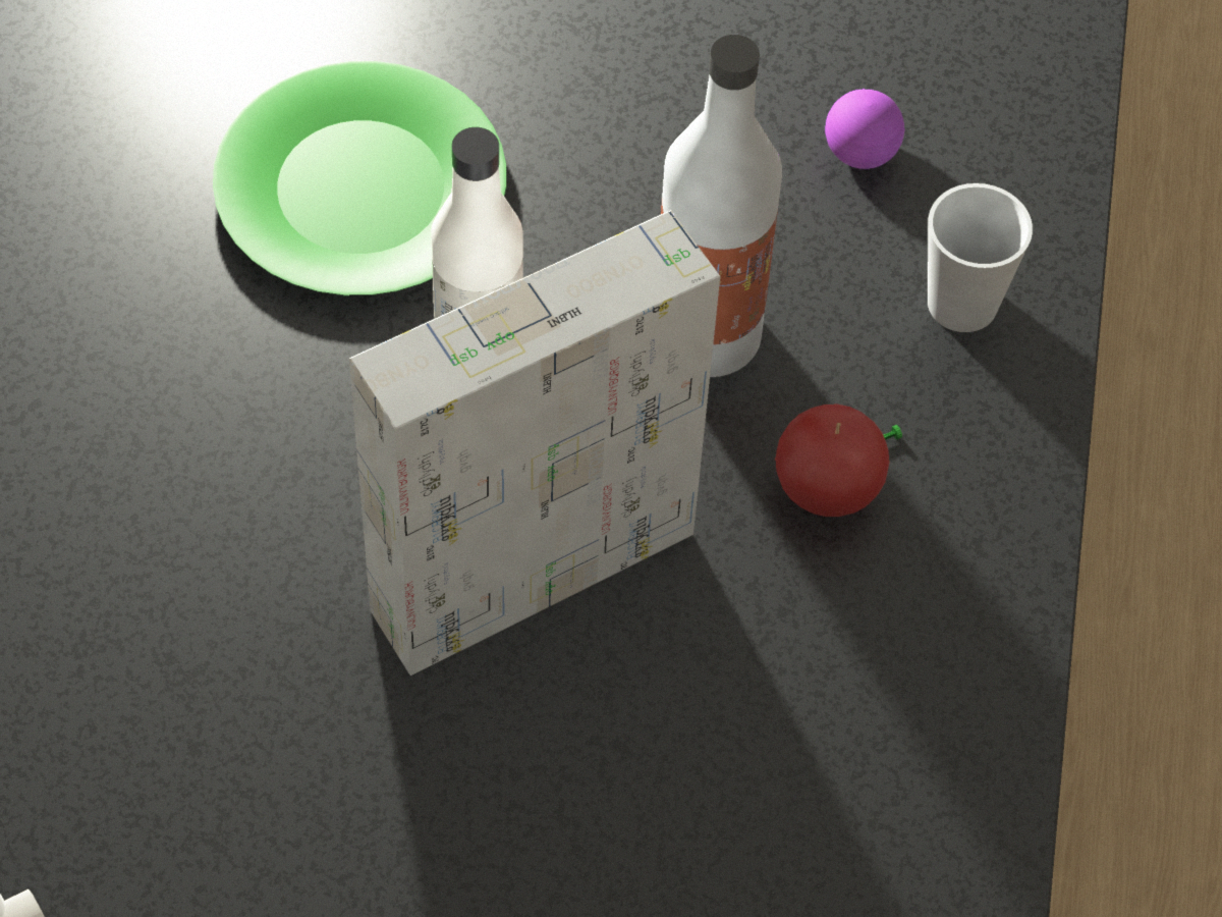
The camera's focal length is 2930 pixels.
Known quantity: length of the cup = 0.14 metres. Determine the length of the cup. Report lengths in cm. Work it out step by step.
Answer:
Real span = 14.0 cm, as given
So the length is 14.0 cm.
